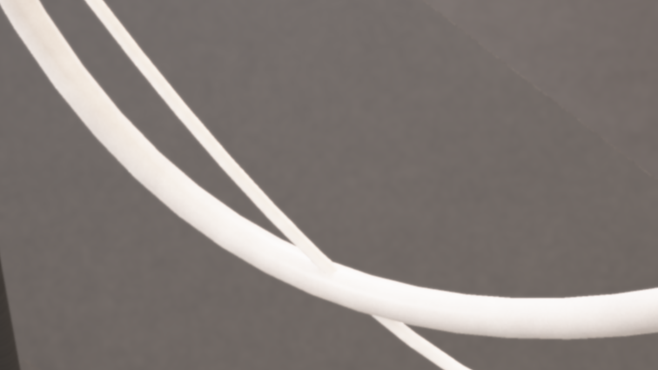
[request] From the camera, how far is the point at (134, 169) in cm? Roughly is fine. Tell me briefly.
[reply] 71 cm from the camera.
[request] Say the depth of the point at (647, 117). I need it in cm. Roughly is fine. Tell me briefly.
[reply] Depth: 202 cm.
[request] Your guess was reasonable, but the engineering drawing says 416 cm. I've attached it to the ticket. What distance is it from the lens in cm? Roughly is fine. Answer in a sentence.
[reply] That's 416 cm.
